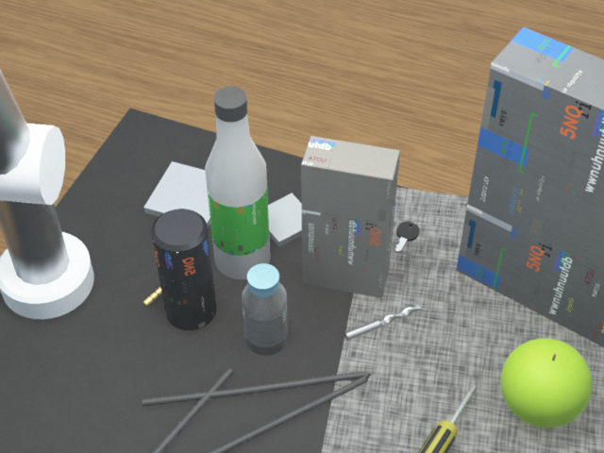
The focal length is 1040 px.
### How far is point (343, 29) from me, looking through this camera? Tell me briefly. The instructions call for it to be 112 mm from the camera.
It's about 2693 mm away.

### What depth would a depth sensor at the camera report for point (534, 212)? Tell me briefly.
Close to 978 mm.

